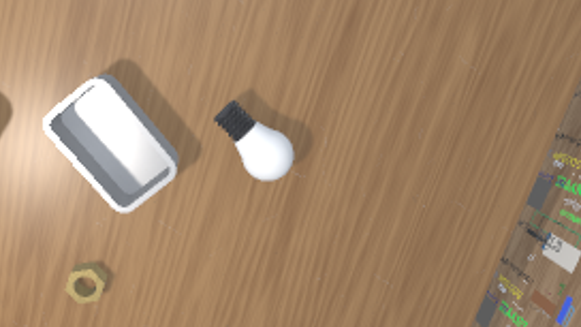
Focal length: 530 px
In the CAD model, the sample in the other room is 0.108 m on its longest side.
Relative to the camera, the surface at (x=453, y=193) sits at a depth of 0.515 m.
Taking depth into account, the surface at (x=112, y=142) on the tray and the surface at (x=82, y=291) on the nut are 0.145 m apart.
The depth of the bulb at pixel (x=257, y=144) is 0.434 m.
